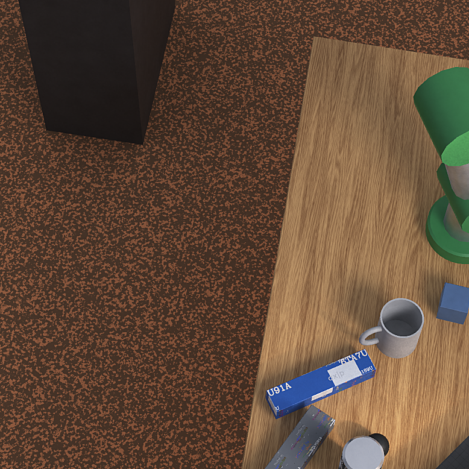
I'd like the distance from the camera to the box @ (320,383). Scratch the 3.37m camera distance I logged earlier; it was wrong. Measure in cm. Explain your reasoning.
Actual size: about 18.8 cm
Opposite edges: (269, 405), (371, 361)
Apparent size = sqrt((371 - 269)^2 + (405 - 361)^2) = 111 px
Focal length: about 1280 px
Depth = focal length * actual size / apparent size = 1280 * 18.8 / 111 = 216.8 cm
